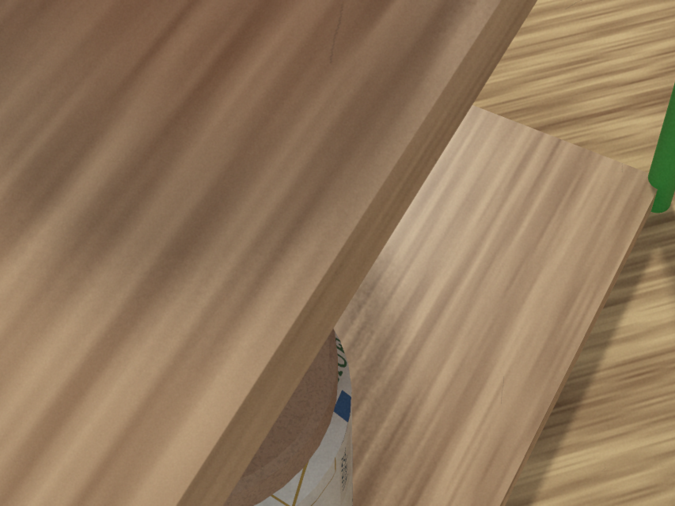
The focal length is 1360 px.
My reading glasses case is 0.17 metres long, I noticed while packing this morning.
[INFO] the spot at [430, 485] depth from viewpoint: 0.479 metres
